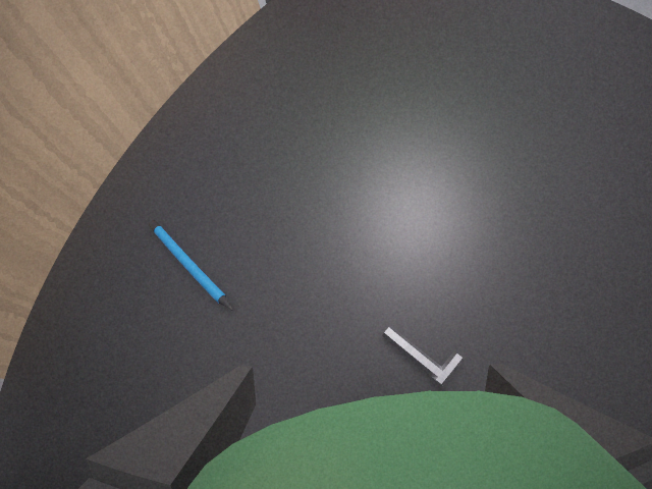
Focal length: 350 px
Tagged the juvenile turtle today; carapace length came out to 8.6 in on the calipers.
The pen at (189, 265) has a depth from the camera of 10.7 in.
